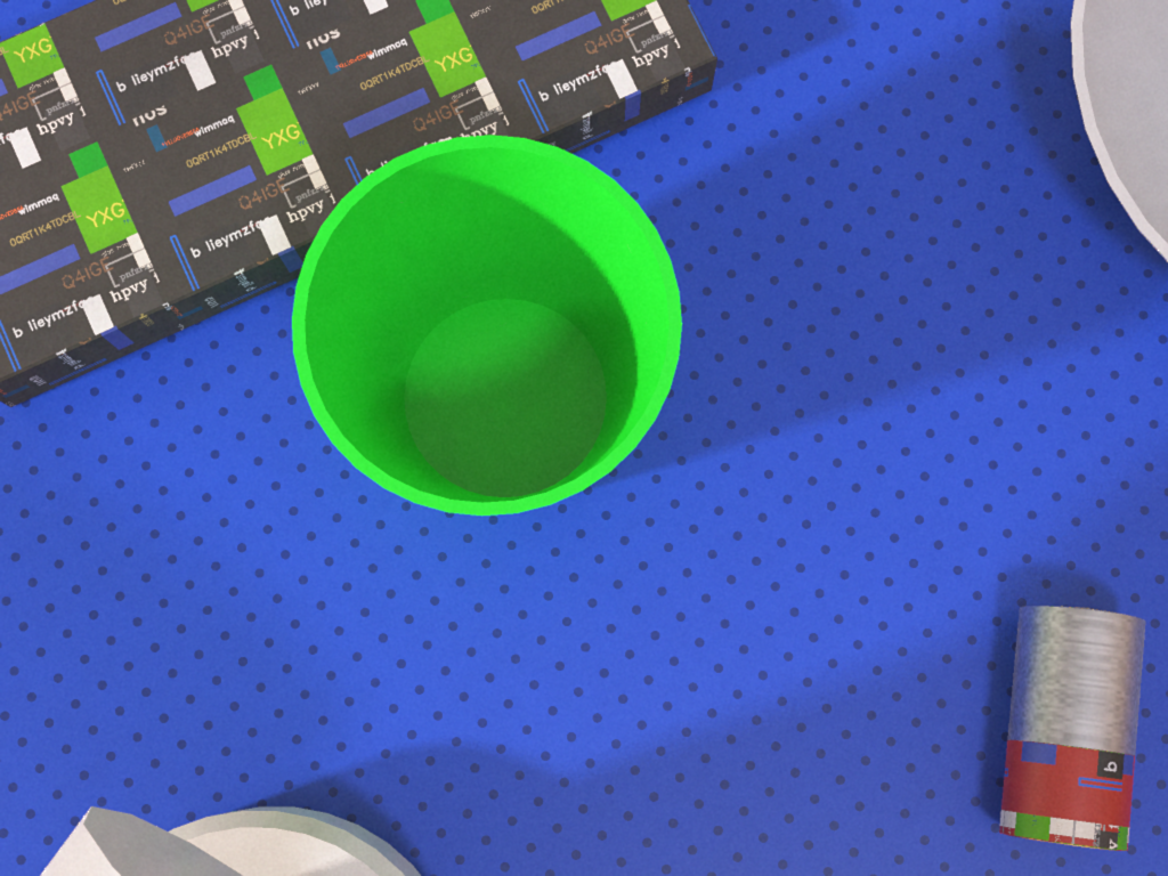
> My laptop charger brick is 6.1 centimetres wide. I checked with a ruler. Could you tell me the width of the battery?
3.2 centimetres
